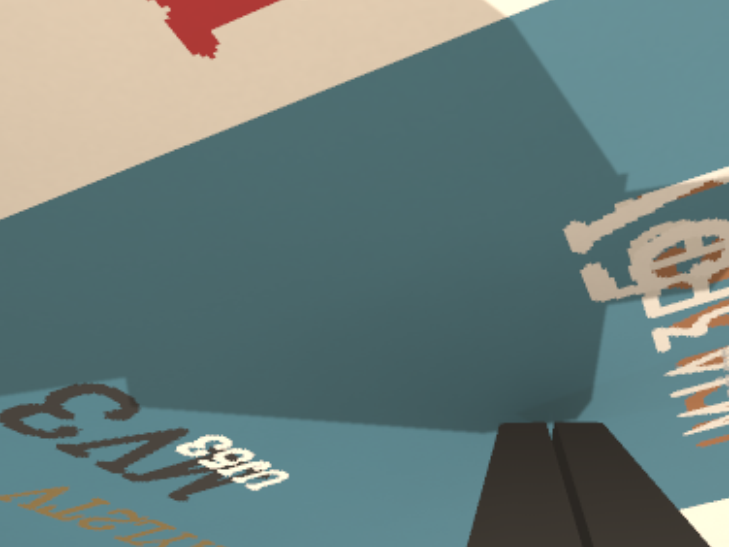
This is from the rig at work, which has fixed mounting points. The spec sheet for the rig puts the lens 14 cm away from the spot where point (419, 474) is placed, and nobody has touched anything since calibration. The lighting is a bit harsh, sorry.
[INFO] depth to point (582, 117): 7.1 cm.
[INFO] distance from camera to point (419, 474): 14 cm.
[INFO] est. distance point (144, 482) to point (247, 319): 4.9 cm.
